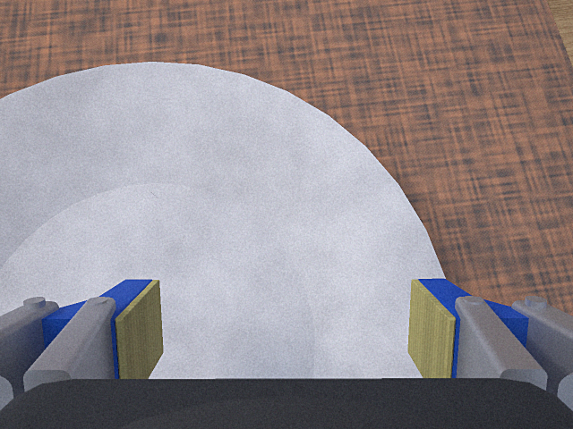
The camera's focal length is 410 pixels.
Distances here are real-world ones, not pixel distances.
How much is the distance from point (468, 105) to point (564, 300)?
4 in
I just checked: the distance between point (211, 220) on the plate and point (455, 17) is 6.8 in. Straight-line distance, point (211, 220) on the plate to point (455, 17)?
6.8 in
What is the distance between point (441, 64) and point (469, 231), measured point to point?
3.6 in
